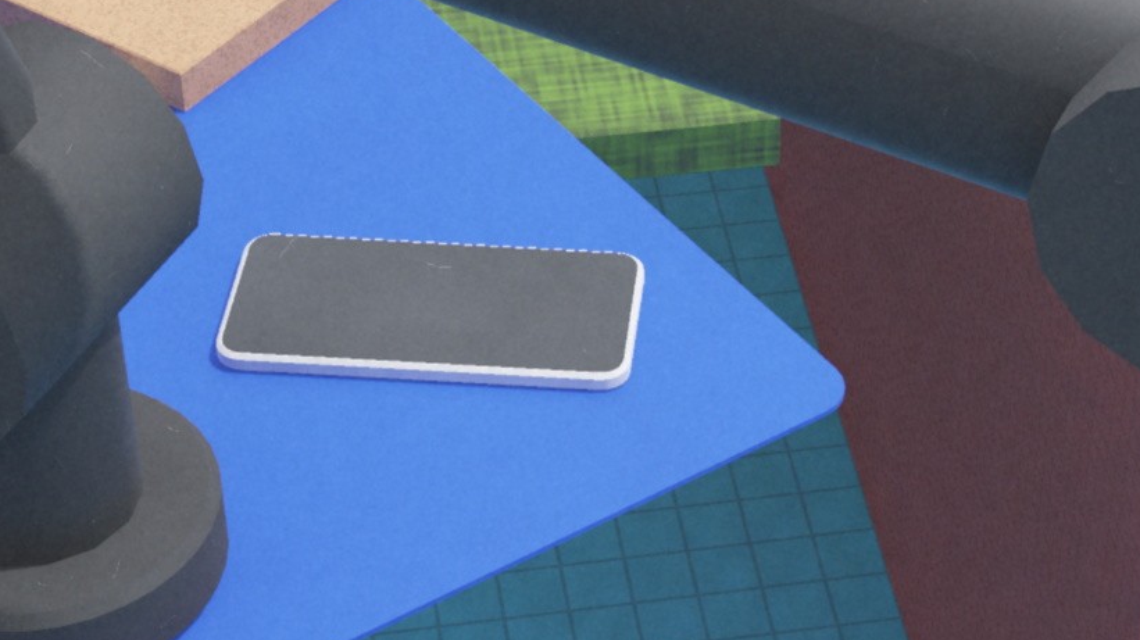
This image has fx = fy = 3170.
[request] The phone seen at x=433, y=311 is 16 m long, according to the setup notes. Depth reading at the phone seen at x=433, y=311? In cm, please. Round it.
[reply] 120 cm
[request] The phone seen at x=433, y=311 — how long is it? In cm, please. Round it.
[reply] It looks closer to 16 cm, so I'd double-check that 16 m.
